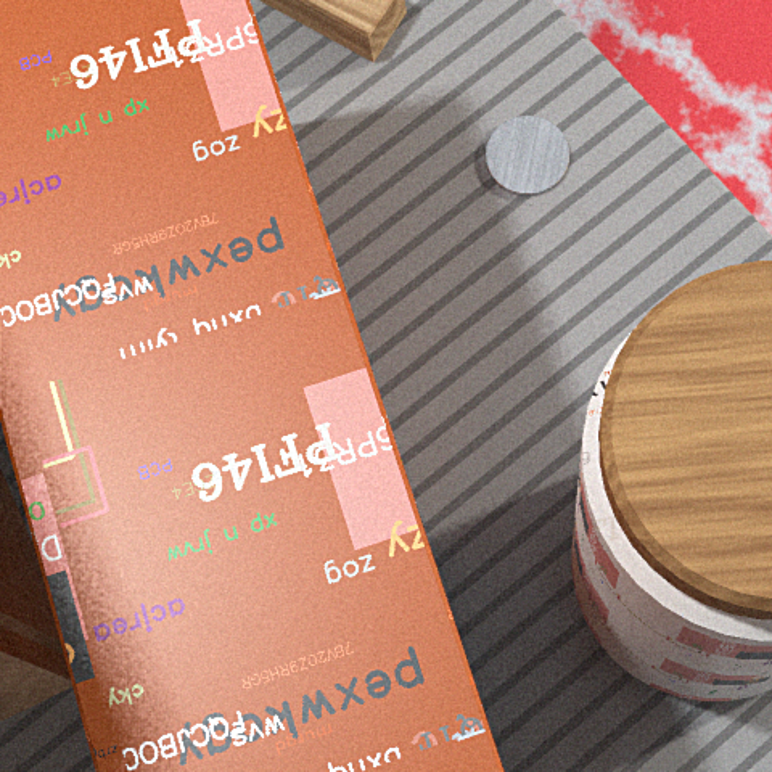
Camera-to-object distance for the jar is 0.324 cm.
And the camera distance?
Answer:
Roughly 0.324 m. The 0.324 cm figure must have the wrong number or unit.
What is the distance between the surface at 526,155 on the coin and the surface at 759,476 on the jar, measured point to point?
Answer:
~0.193 m
